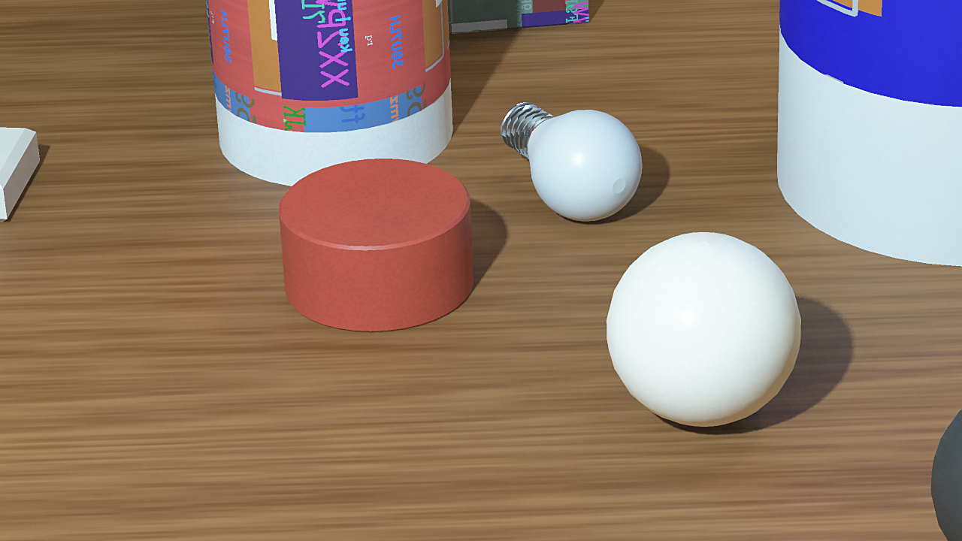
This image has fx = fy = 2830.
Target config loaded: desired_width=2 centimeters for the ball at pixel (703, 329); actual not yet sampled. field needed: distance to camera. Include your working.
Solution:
True size ≈ 3.9 cm
Edges: (611, 360), (795, 298)
Apparent size = sqrt((795 - 611)^2 + (360 - 298)^2) = 194 px
Depth = focal length * true size / apparent size = 2830 * 3.9 / 194 = 56.9 cm
